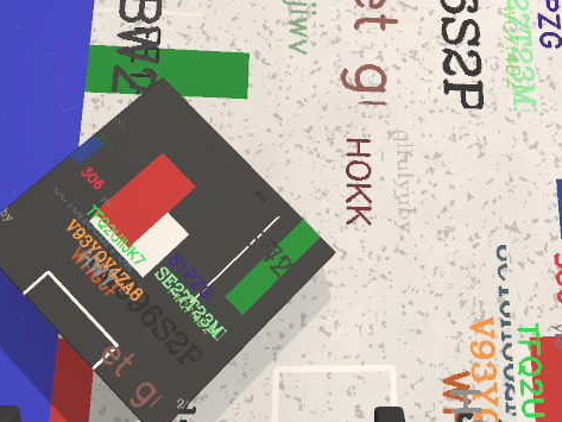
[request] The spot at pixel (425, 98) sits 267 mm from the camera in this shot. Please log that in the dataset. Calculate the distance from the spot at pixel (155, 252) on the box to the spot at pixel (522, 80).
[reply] I get 203 mm.
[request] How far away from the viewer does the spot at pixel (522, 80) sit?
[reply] Depth: 270 mm.
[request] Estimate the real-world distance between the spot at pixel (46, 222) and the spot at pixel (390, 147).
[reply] I get 155 mm.
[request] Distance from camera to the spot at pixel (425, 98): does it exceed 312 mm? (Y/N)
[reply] N.
